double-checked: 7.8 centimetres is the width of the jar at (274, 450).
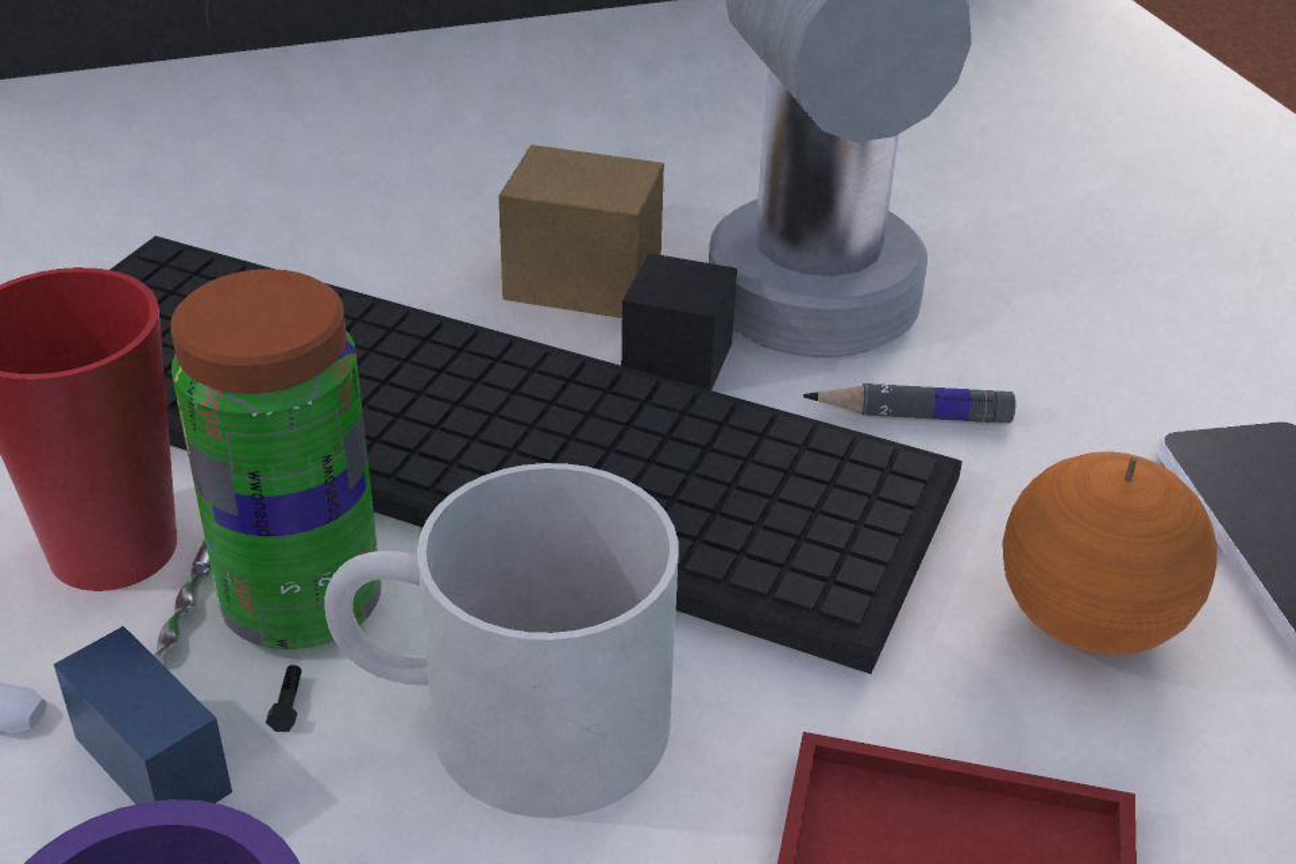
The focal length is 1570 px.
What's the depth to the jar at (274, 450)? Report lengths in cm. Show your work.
True size ≈ 7.8 cm (from the question)
Opposite edges: (192, 476), (365, 441)
Apparent size = √((365 − 192)² + (476 − 441)²) = 177 px
Distance from the camera = focal length × true size / apparent size = 1570 × 7.8 / 177 = 69.2 cm
